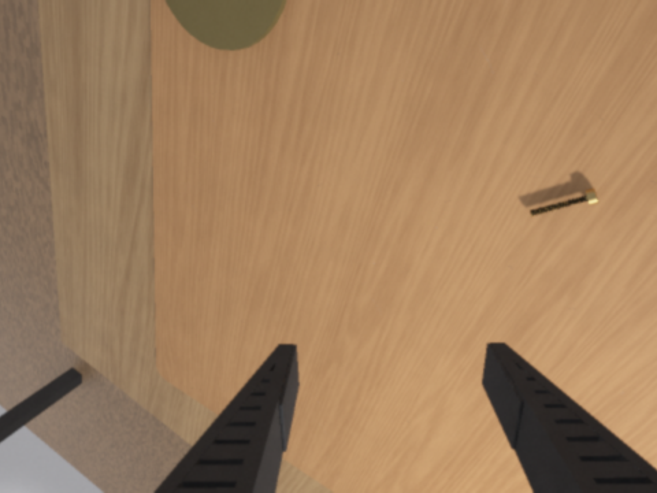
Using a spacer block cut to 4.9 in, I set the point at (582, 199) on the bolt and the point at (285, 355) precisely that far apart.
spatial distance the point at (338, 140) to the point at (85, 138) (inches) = 7.3
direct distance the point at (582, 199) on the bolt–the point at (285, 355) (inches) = 4.9
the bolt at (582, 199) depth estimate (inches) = 5.3
